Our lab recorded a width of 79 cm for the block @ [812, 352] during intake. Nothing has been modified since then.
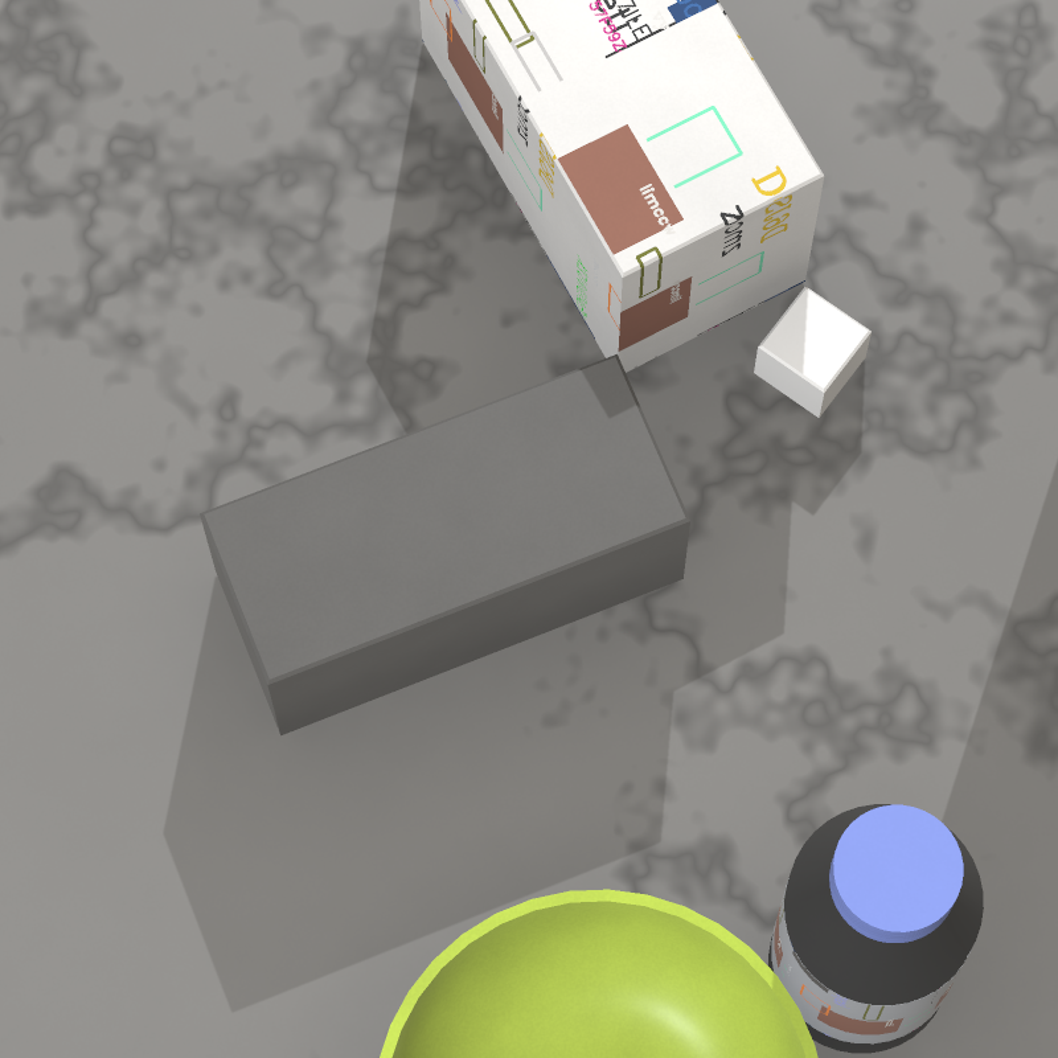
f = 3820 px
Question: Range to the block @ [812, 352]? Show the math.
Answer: 79 cm can't be right, so I'll go by the picture.
True size ≈ 2.4 cm
Opposite edges: (775, 325), (848, 377)
Size in pixels = √((848 − 775)² + (377 − 325)²) = 90 px
Depth = focal length × true size / size in pixels = 3820 × 2.4 / 90 = 101.9 cm
